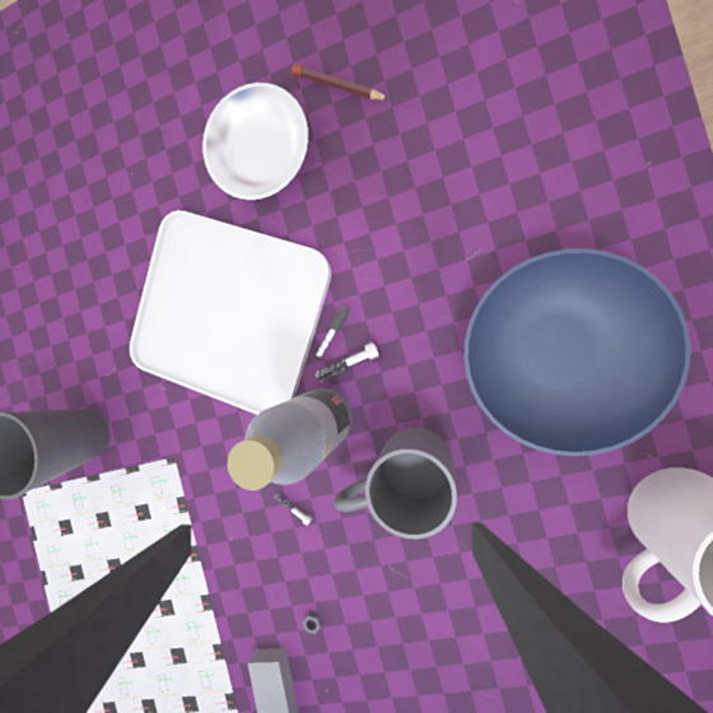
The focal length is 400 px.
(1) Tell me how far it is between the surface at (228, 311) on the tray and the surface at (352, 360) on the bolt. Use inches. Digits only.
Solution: 5.4
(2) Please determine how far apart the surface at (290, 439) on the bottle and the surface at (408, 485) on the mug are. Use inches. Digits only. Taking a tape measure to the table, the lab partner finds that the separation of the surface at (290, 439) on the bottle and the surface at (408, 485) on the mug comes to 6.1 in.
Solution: 6.1
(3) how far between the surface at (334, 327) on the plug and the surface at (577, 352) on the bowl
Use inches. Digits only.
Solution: 8.2
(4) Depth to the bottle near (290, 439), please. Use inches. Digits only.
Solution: 10.4
